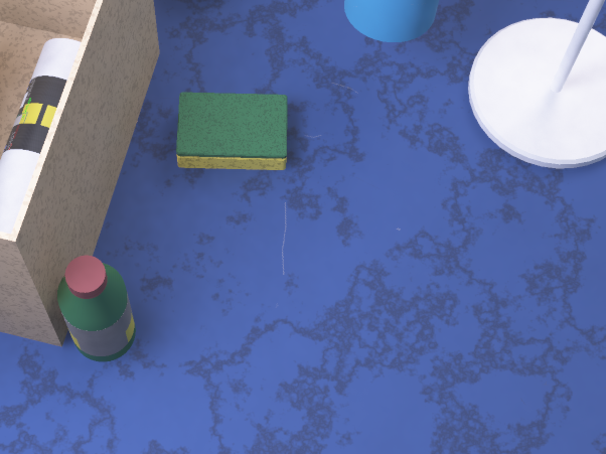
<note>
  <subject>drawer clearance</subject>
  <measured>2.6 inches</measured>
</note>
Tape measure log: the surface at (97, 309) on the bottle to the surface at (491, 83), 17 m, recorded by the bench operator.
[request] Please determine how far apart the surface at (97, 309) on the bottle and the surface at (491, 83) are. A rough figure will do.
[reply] 17 m can't be right. It looks like about 17 inches.
